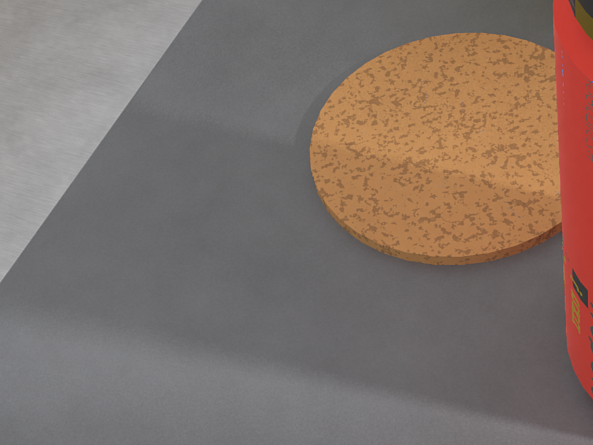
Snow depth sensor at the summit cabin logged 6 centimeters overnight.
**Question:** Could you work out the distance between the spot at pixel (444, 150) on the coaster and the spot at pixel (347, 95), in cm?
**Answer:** 4.1

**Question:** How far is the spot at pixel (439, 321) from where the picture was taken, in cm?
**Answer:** 41.4

